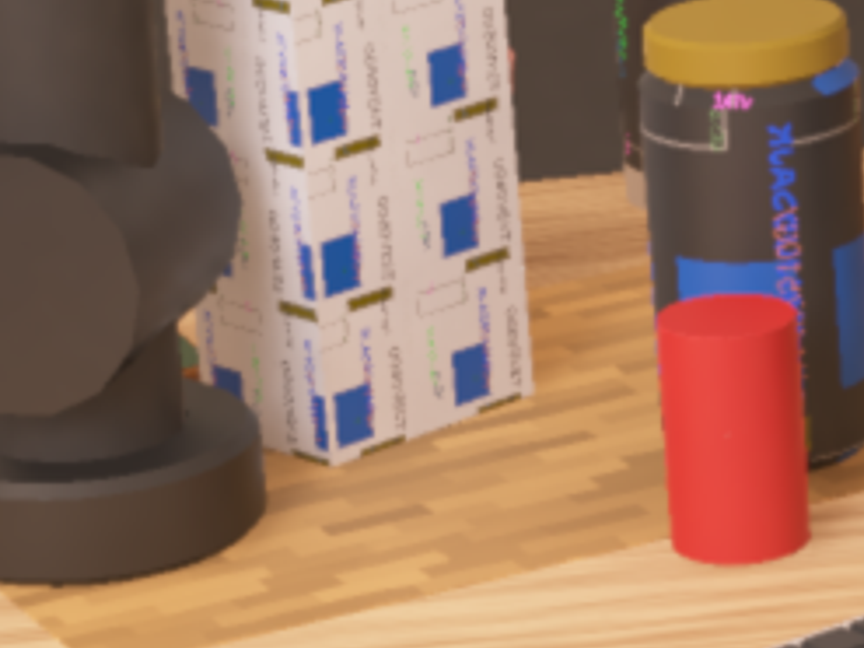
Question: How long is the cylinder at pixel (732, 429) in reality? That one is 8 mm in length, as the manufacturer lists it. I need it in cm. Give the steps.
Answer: 8 mm can't be right, so I'll go by the picture.
Depth ≈ 172.6 cm
Opposite edges: (724, 294), (743, 563)
Apparent size = √((743 − 724)² + (563 − 294)²) = 270 px
Focal length ≈ 5530 px
Physical size = depth × apparent size ÷ focal length = 172.6 × 270 ÷ 5530 = 8.4 cm
